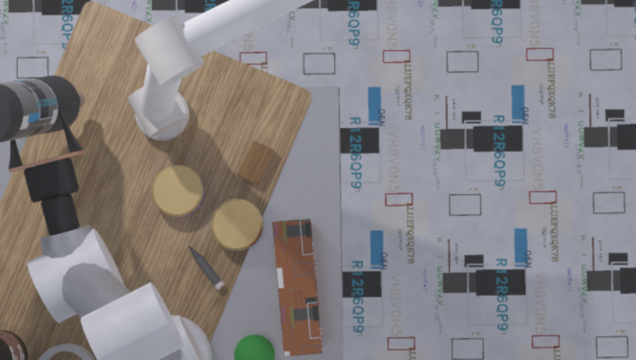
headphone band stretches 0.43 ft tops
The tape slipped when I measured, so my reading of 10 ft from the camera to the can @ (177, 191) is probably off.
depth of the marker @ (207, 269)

10.4 ft

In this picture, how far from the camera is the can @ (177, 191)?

10.4 ft

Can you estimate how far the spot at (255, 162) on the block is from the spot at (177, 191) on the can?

0.4 ft

